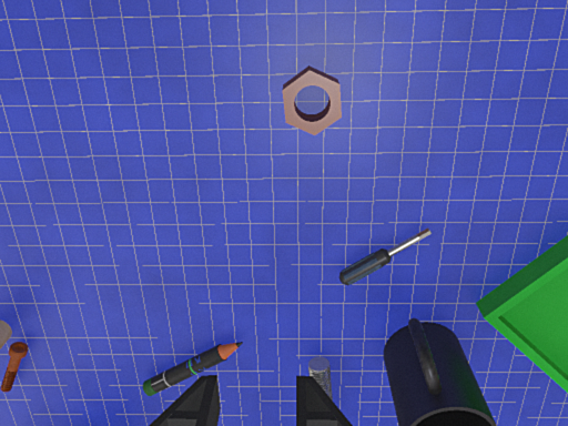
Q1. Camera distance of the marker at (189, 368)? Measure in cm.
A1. 44 centimetres, roughly.

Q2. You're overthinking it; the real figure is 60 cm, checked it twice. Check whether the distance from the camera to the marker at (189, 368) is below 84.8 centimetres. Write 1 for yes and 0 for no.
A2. 1

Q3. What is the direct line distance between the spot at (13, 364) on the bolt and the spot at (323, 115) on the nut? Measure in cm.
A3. 49.6 centimetres

